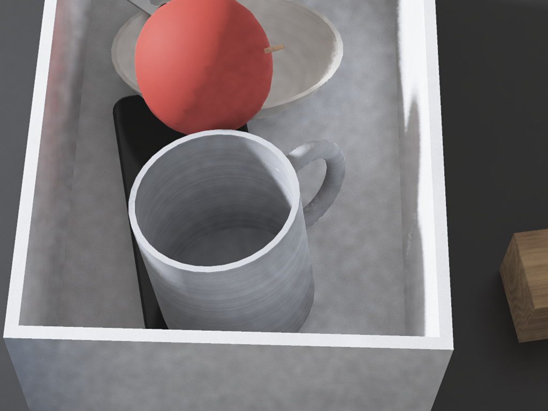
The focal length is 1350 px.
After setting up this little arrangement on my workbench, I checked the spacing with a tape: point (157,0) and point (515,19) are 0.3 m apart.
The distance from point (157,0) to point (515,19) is 0.3 m.
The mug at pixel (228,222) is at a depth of 0.991 m.
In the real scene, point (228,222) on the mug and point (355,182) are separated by 0.114 m, point to point.
